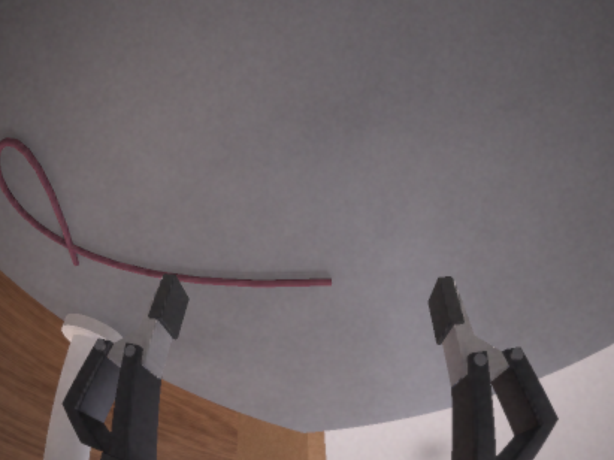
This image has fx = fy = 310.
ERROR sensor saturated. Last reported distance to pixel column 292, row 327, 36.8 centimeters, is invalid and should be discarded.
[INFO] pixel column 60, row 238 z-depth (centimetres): 21
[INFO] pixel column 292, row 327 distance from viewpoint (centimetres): 30.9
